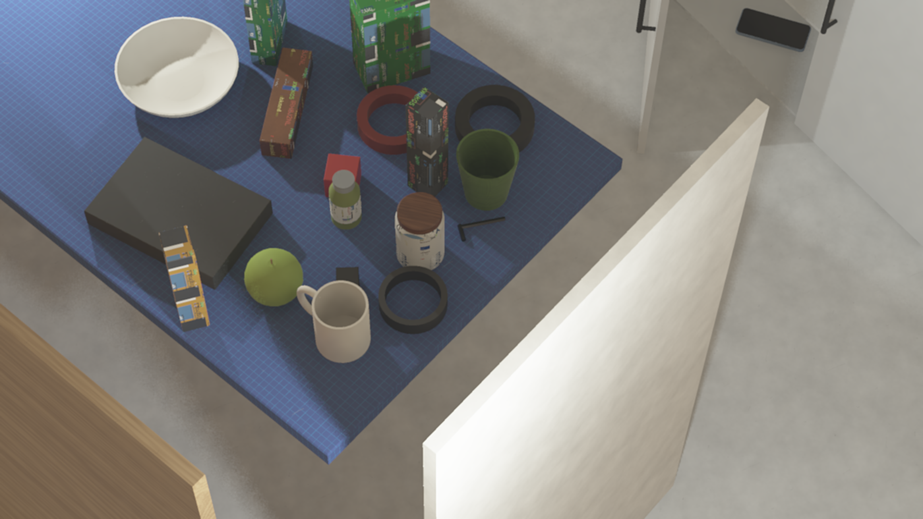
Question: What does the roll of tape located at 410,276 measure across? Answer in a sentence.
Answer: The span of the roll of tape located at 410,276 from edge to edge is 0.09 meters.

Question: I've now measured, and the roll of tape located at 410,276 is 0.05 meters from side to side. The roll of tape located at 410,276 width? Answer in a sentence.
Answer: For the roll of tape located at 410,276, the width is 0.05 meters.

